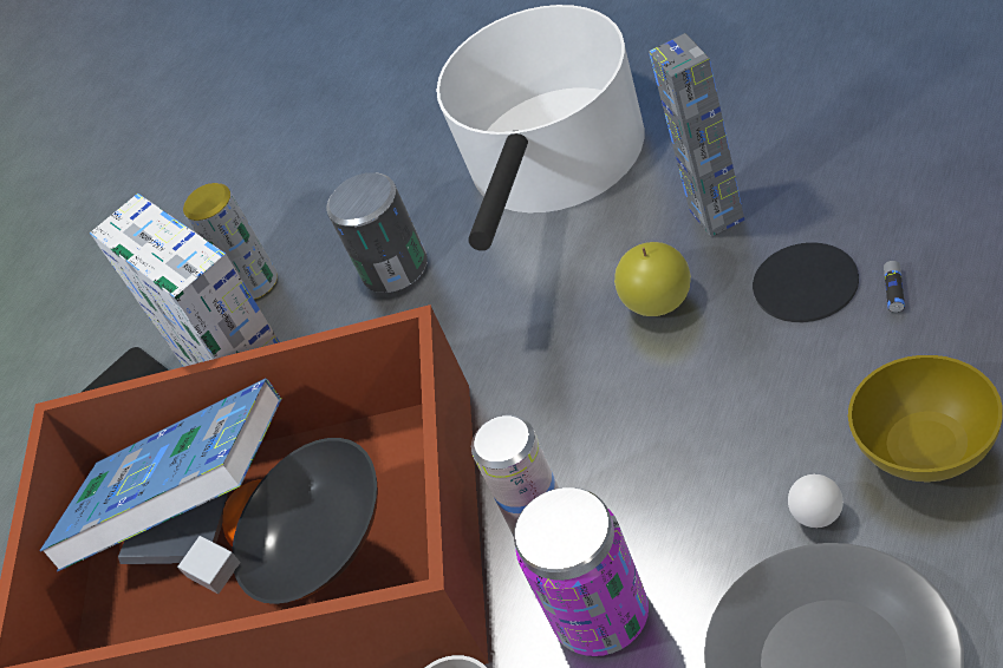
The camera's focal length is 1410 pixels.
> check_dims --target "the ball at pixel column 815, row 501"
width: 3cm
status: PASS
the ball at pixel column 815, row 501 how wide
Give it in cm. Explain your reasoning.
Actual size = 3.0 cm (as stated)
So the width is 3.0 cm.
